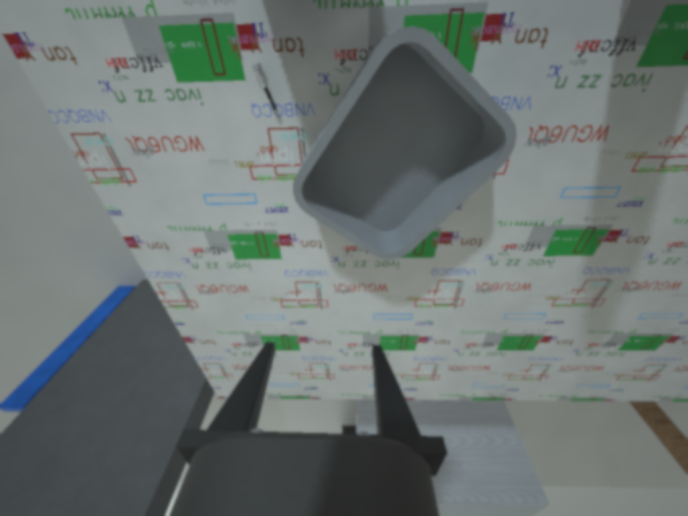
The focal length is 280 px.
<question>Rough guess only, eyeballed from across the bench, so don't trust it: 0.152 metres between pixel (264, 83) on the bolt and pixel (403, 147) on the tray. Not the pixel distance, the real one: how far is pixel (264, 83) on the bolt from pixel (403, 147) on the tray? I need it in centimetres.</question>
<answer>11.8</answer>
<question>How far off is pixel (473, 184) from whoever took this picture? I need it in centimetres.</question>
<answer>21</answer>
